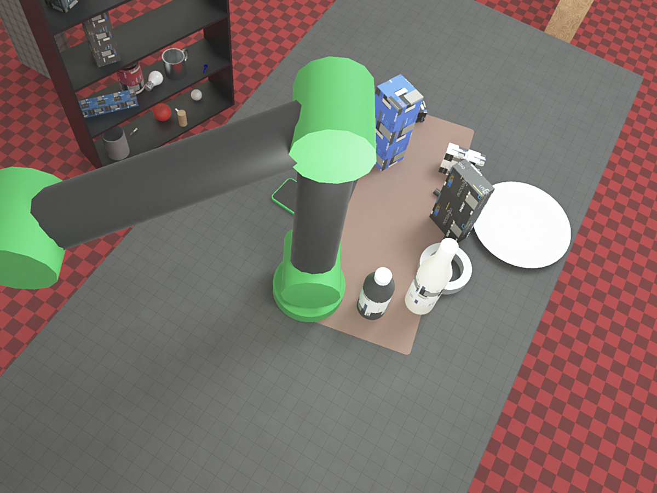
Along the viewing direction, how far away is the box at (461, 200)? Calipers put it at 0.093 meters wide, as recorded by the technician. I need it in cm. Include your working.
Physical size: about 9.3 cm (as stated)
Edge pixels: (441, 189), (481, 212)
Size in pixels = sqrt((481 - 441)^2 + (212 - 189)^2) = 46 px
Focal length: about 610 px
Depth = focal length * physical size / size in pixels = 610 * 9.3 / 46 = 123.3 cm
